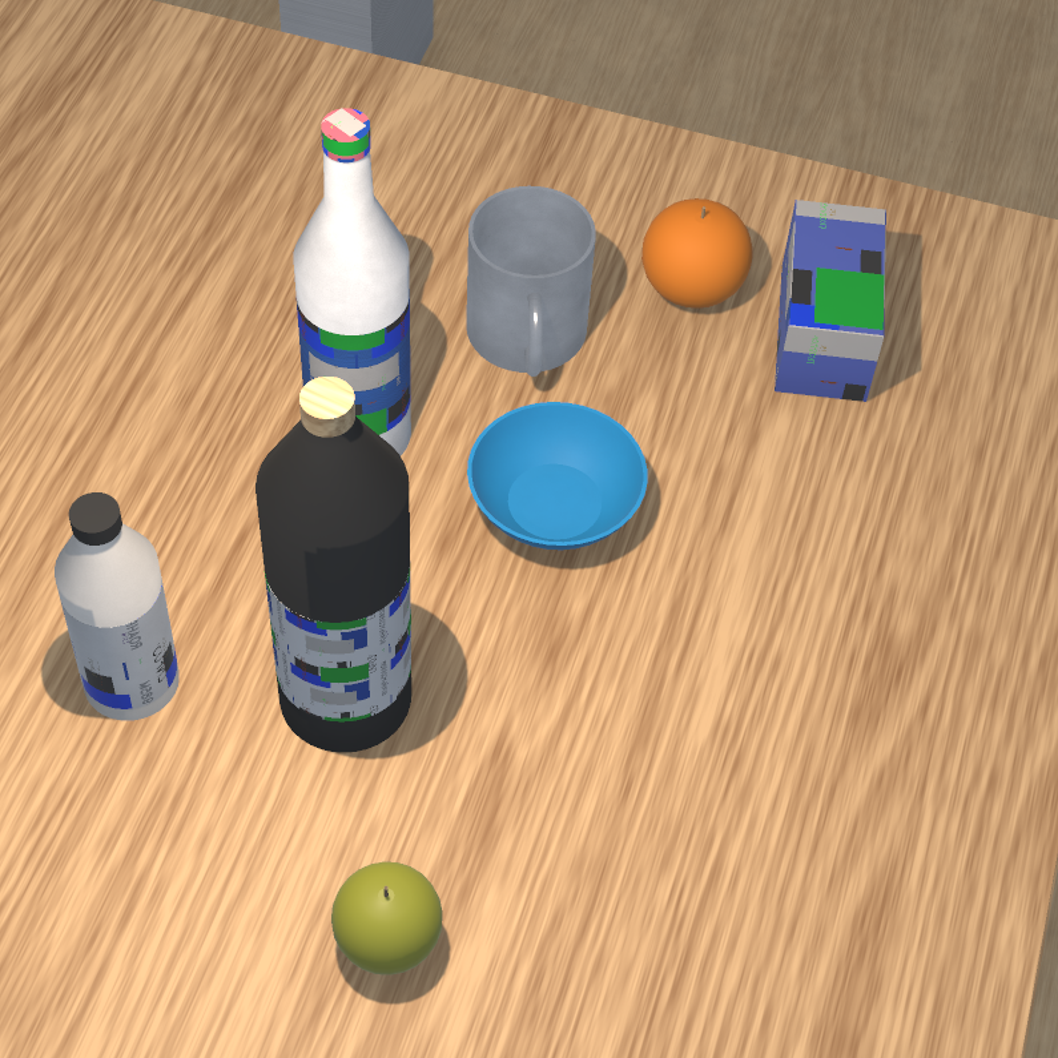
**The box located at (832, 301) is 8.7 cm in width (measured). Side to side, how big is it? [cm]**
8.7 cm.

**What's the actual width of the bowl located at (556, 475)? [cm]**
Approximately 14.6 cm.

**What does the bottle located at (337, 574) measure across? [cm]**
Approximately 9.9 cm.

